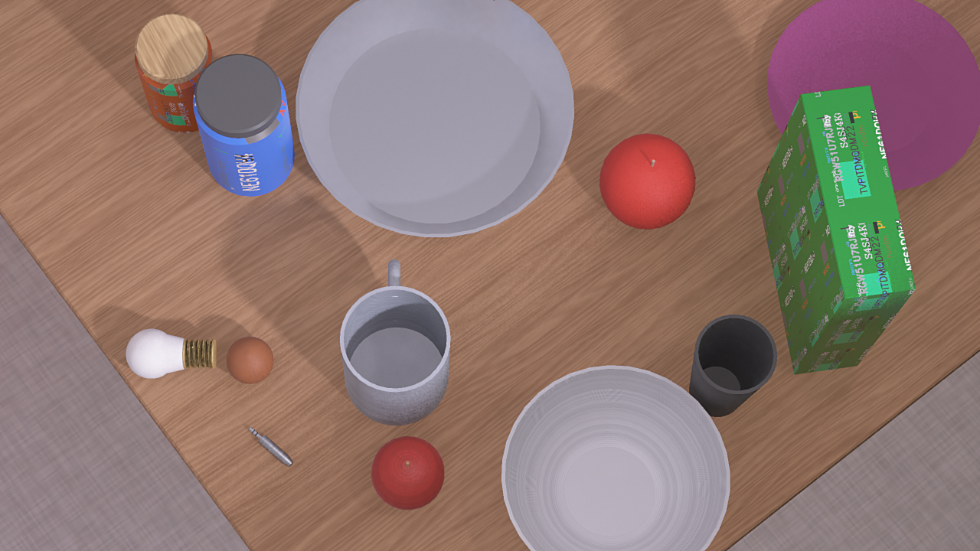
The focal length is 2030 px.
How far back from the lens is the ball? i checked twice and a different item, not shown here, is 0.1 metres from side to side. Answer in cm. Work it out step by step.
True size ≈ 3.9 cm
Endpoints: (233, 376), (266, 343)
Size in the image = √((266 - 233)² + (376 - 343)²) = 47 px
Depth = focal length · true size / size in the image = 2030 · 3.9 / 47 = 168.4 cm
